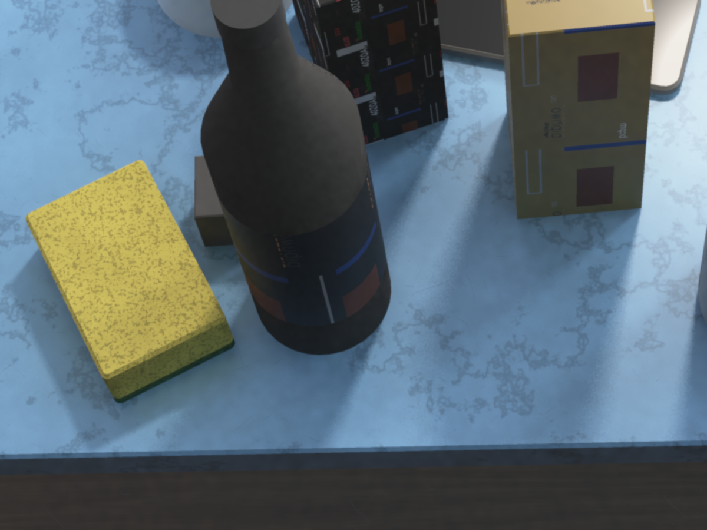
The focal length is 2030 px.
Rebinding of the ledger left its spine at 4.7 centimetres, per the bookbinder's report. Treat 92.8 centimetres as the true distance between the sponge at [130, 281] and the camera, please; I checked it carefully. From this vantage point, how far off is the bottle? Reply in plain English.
That's 79.3 centimetres.

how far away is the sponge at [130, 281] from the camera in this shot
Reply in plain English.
92.8 centimetres.

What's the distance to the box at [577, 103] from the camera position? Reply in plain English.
It's 86.2 centimetres away.

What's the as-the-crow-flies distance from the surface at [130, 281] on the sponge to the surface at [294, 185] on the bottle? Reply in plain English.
It comes to 16.1 centimetres.

